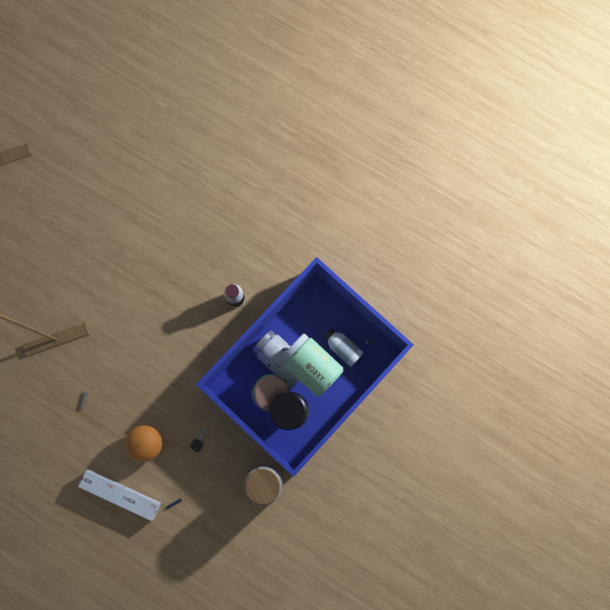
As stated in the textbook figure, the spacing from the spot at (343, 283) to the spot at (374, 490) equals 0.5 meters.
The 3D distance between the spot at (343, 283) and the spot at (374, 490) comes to 0.5 meters.
